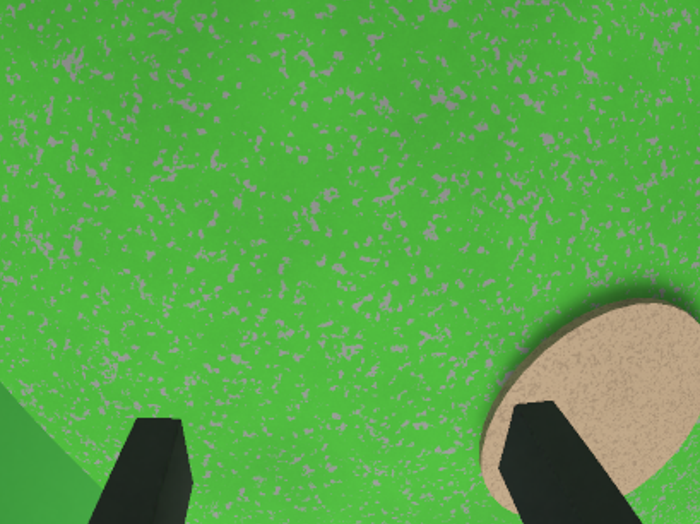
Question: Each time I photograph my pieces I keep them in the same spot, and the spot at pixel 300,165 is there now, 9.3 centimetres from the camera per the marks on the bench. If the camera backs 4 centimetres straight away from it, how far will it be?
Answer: 13.3 centimetres

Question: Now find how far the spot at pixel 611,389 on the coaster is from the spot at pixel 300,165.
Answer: 9.4 centimetres

